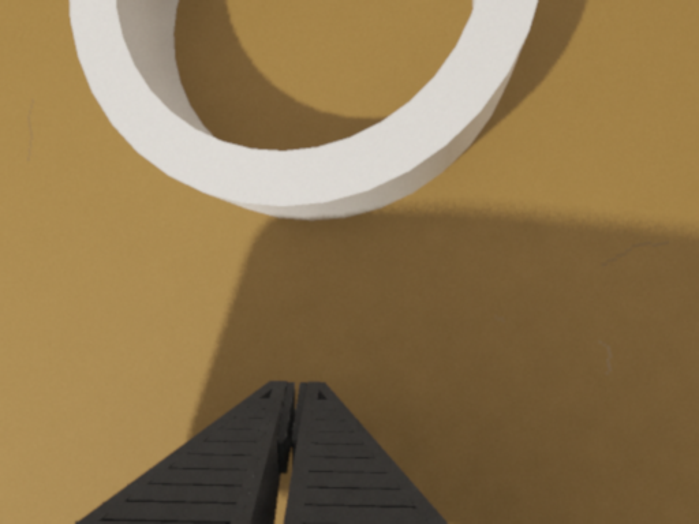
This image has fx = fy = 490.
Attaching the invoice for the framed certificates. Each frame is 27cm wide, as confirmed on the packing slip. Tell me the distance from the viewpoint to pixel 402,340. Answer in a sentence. Pixel 402,340 is at a depth of 11.4cm.
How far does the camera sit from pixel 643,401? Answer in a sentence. Seen from the camera, pixel 643,401 lies at a depth of 10.6cm.
